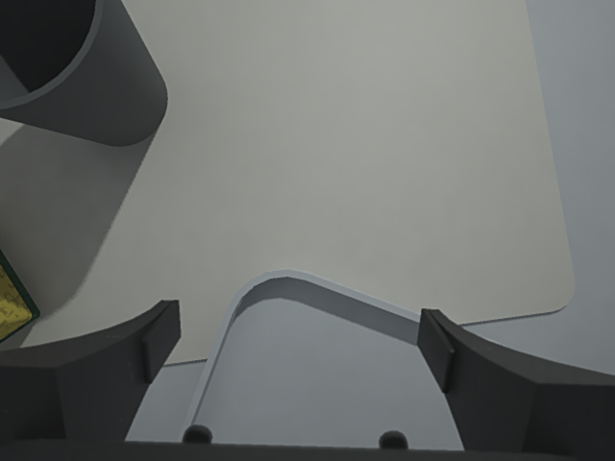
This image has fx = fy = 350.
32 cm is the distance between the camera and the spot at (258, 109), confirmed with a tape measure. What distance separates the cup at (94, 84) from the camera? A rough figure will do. 21 cm
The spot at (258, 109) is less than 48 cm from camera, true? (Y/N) Y
